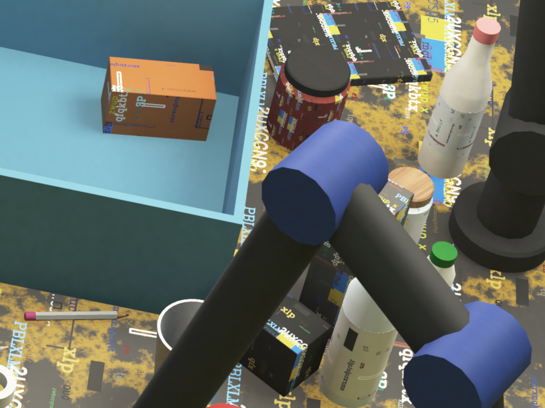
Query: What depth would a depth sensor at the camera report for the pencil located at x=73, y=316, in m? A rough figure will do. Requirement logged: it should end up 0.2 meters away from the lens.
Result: 2.7 meters
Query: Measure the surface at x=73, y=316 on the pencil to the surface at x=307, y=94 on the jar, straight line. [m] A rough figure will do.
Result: 0.4 meters
